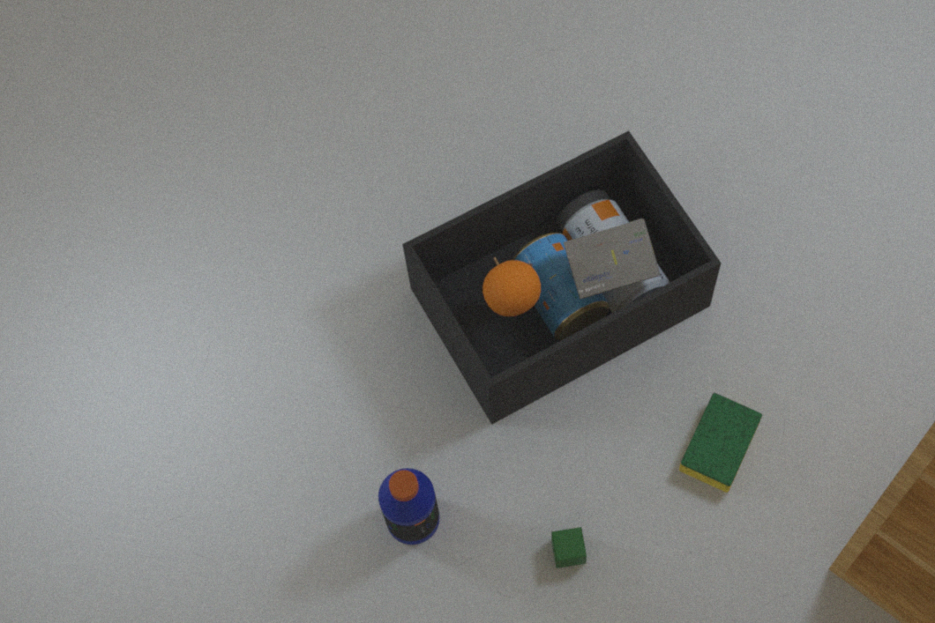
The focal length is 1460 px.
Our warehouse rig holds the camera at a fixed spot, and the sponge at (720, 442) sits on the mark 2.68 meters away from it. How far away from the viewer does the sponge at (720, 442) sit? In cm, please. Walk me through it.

Distance from the camera ≈ 268.0 cm (as stated)
Answer: 268.0 cm
